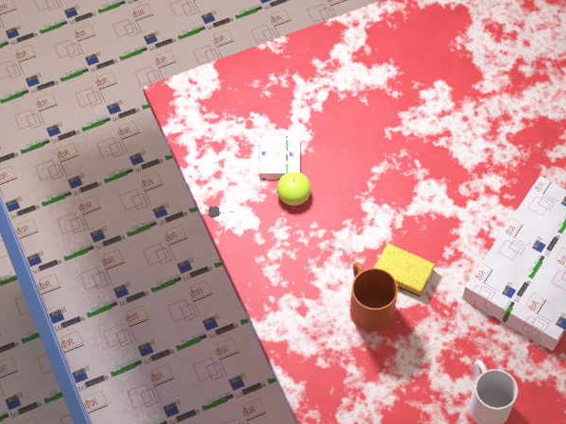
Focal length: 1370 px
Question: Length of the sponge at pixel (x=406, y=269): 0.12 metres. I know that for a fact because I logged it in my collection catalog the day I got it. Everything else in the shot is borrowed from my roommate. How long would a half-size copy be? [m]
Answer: 0.06 metres.

